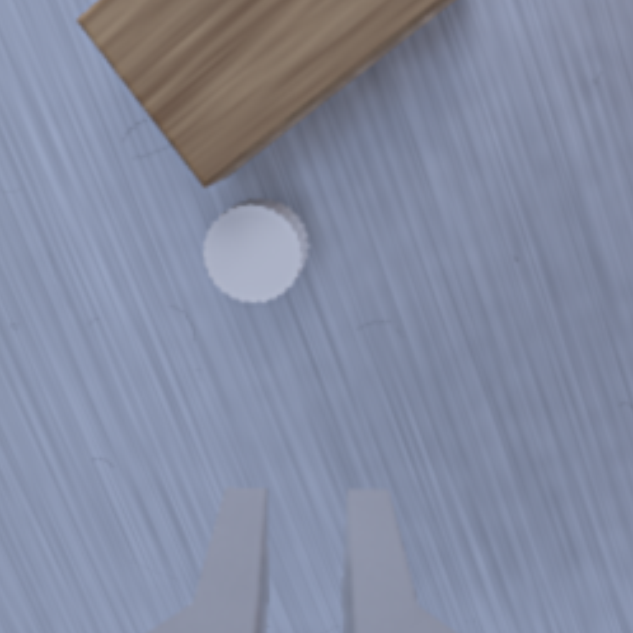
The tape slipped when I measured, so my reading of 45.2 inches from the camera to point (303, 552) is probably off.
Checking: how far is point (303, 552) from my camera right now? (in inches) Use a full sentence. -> The camera is separated from point (303, 552) by 9.1 inches.
